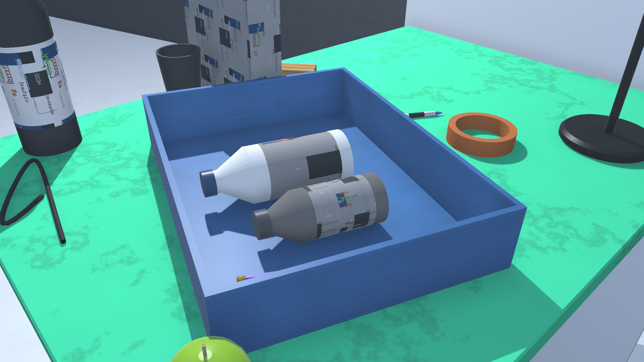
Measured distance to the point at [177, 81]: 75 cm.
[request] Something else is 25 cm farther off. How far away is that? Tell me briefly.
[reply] Going by the figure you gave, it's 100 cm.
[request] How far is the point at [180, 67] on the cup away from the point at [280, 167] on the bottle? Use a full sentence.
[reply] As the crow flies, the point at [180, 67] on the cup to the point at [280, 167] on the bottle is 28.8 cm.
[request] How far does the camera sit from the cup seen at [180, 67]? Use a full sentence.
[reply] The distance from the camera to the cup seen at [180, 67] is 73.7 cm.
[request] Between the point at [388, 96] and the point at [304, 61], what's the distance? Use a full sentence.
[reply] The straight-line distance between the point at [388, 96] and the point at [304, 61] is 22.9 cm.
